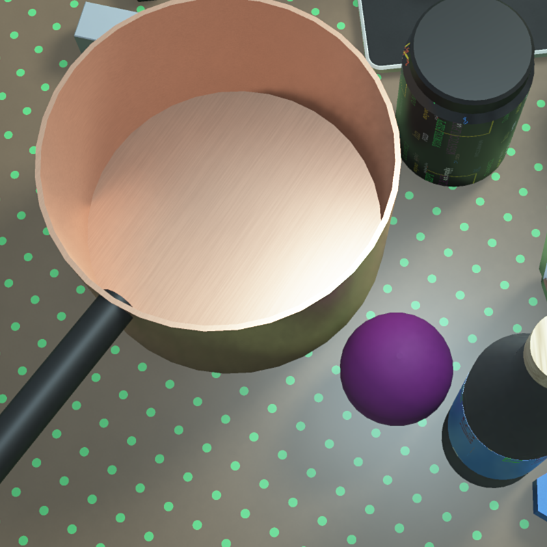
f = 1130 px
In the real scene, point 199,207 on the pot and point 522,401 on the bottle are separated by 11.5 inches, point to point.
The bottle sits 20.2 inches from the camera.
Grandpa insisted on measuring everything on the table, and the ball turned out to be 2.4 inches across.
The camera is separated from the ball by 23.5 inches.
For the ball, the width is 2.4 inches.
